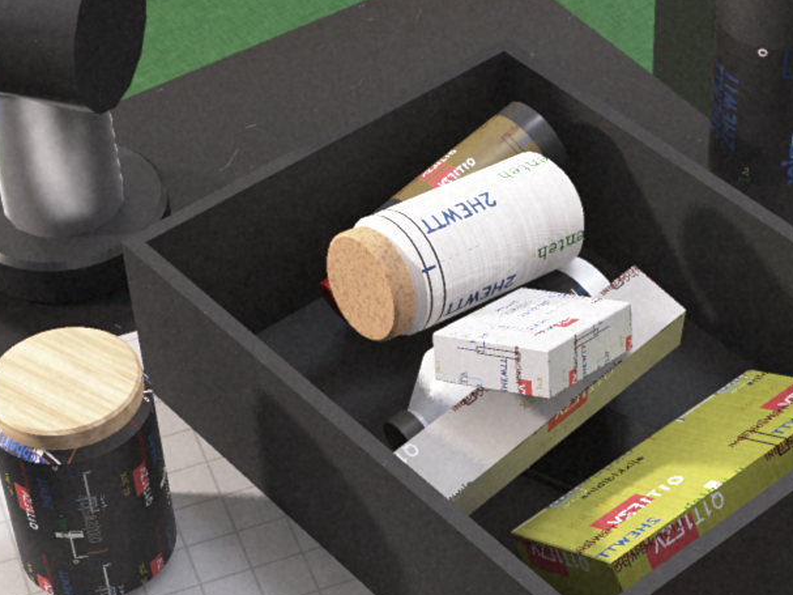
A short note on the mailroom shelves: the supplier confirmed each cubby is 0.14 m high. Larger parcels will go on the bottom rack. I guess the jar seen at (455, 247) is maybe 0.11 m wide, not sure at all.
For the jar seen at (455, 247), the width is 0.07 m.
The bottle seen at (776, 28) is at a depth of 1.36 m.
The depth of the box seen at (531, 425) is 1.22 m.
